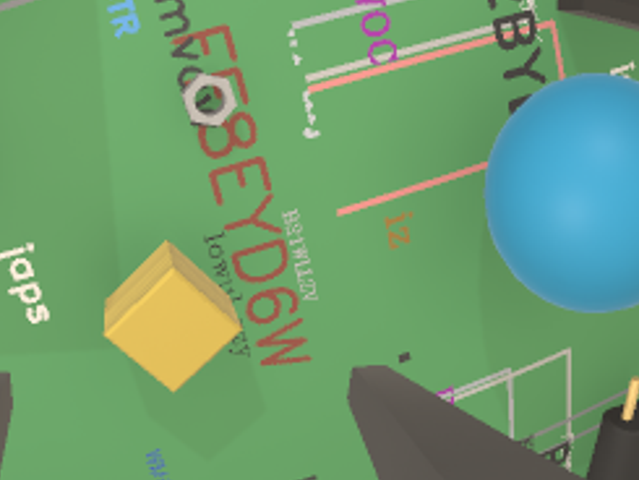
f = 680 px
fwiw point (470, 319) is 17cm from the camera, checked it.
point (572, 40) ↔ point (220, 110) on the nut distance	8.9cm
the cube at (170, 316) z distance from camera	12.7cm
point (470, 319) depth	17cm
